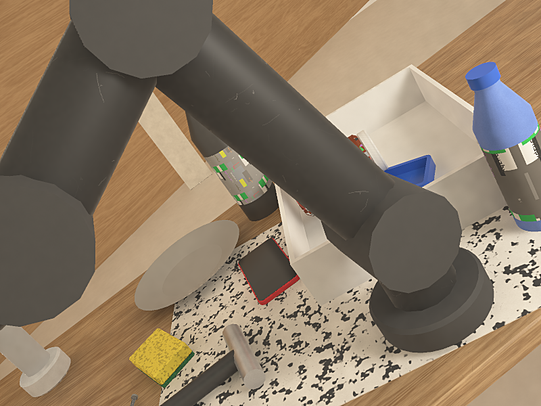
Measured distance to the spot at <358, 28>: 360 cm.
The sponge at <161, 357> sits 56 cm from the camera.
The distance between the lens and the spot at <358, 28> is 360 cm.
